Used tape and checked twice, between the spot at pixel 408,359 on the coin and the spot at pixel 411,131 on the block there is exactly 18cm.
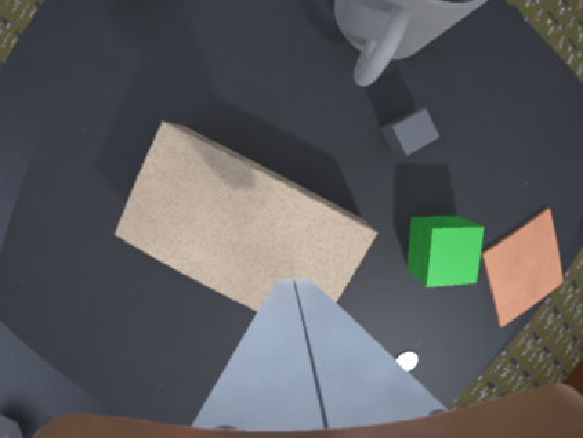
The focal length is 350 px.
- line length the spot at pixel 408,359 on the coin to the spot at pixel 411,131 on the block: 18cm
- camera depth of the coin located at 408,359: 26cm
